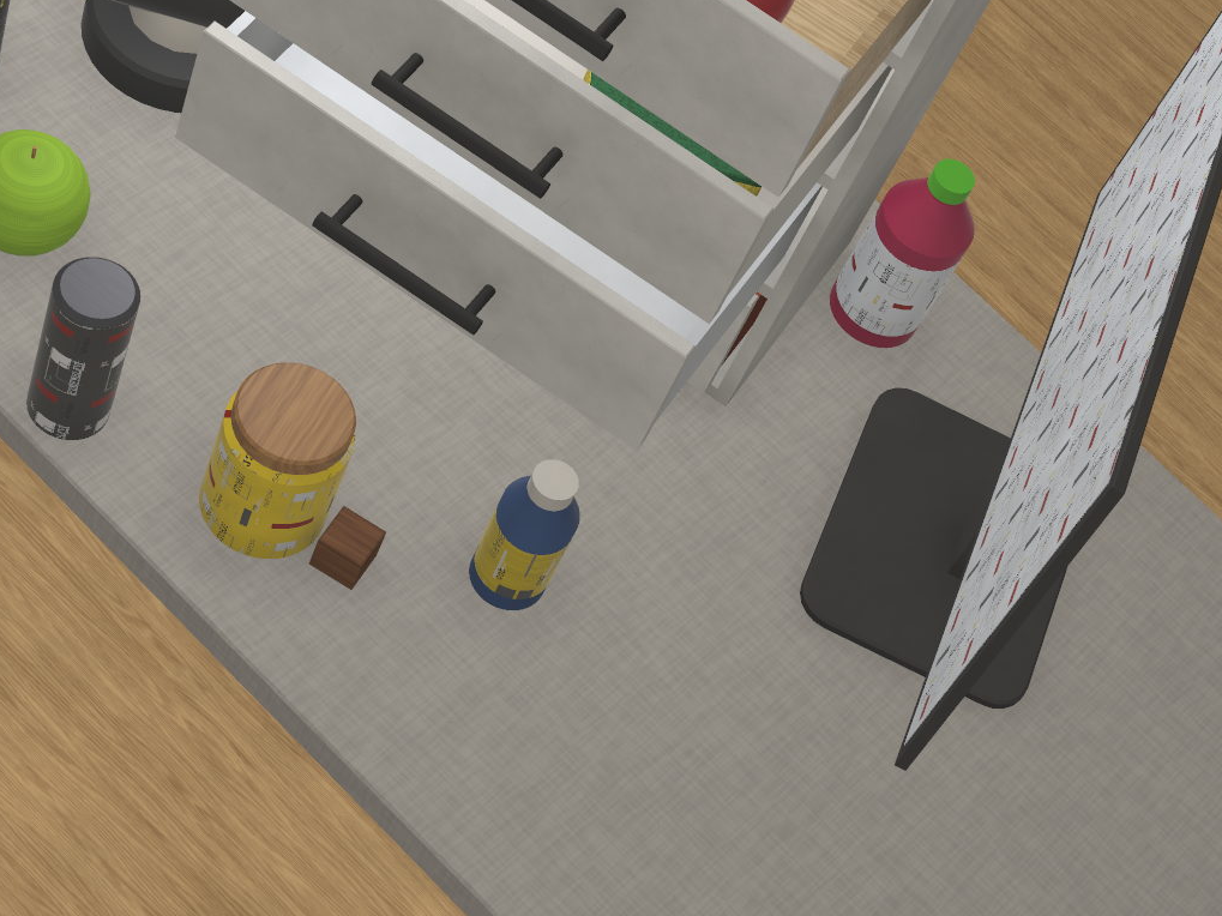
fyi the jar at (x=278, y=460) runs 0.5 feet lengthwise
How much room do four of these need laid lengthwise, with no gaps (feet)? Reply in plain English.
That would be 2 feet.

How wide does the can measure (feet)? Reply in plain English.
0.2 feet wide.

